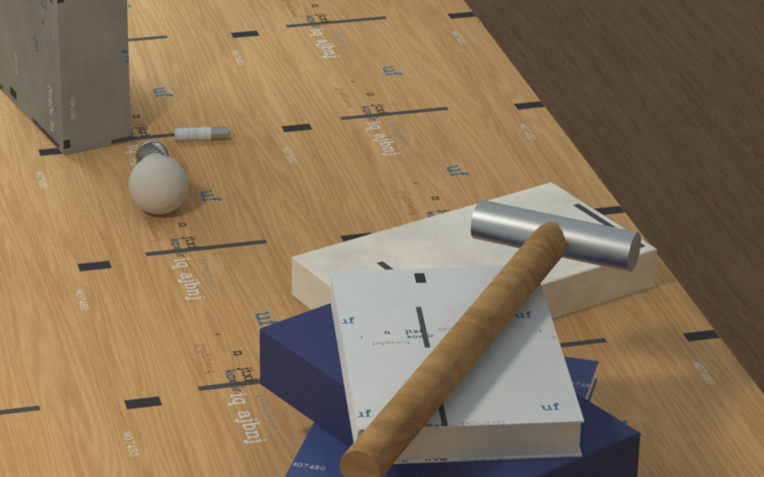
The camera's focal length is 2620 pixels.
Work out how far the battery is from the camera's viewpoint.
approximately 2.13 m
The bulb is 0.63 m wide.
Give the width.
It looks closer to 0.04 m, so I'd double-check that 0.63 m.
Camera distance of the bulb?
approximately 1.99 m
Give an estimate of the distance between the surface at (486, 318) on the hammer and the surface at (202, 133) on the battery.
approximately 0.58 m
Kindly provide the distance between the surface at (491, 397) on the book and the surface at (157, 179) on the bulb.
approximately 0.5 m
